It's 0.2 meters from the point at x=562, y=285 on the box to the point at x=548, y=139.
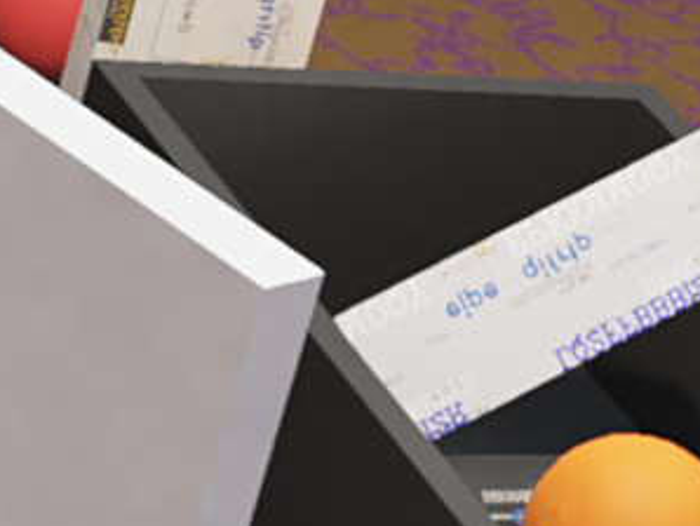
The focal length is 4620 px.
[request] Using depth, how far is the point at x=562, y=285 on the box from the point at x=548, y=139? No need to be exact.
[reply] 0.2 meters.
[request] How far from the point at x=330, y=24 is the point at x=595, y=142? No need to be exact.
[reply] 2.6 meters.
